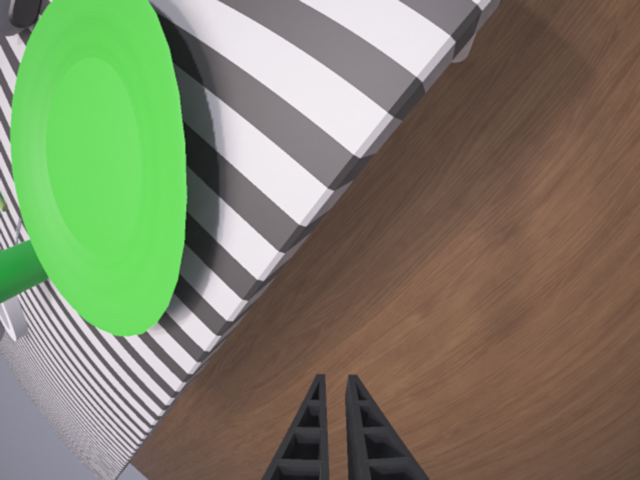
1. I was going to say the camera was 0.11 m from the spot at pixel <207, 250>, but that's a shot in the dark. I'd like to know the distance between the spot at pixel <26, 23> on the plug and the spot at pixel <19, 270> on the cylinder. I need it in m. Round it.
approx 0.19 m
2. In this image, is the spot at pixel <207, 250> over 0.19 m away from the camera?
No
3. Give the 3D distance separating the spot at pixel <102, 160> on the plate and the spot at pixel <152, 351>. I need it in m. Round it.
0.11 m
